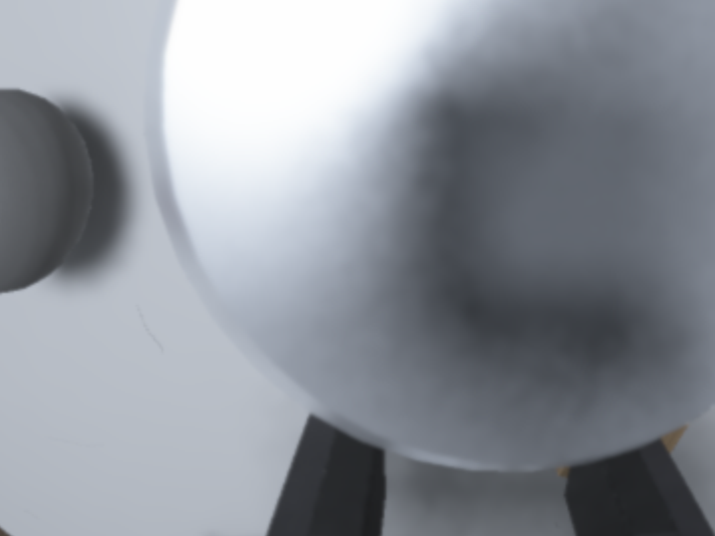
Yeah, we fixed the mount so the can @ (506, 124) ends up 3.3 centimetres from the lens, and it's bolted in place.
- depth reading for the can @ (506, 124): 3.3 centimetres
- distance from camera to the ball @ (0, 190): 9.1 centimetres
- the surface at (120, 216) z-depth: 13.3 centimetres
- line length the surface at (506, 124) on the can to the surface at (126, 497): 17.9 centimetres
